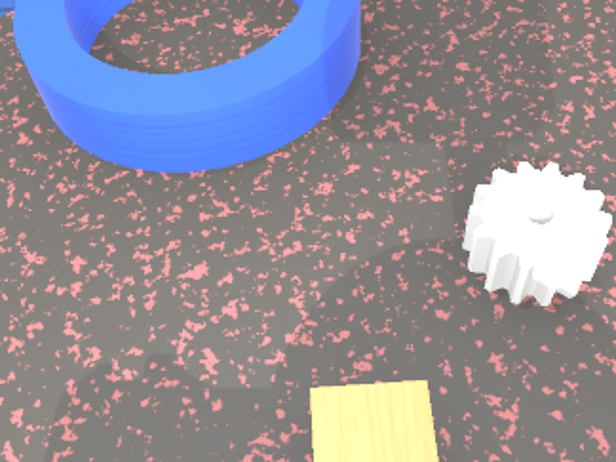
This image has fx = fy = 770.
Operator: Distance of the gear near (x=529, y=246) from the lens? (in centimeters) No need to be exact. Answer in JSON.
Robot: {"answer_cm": 18}
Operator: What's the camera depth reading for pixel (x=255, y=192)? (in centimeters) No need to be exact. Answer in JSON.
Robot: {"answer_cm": 22}
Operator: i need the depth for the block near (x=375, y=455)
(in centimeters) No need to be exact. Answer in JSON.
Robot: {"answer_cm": 16}
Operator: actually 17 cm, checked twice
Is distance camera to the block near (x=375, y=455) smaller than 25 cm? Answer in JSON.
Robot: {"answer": true}
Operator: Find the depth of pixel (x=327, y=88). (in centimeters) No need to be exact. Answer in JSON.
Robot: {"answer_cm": 25}
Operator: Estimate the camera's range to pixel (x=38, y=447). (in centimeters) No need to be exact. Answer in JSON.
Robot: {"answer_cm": 20}
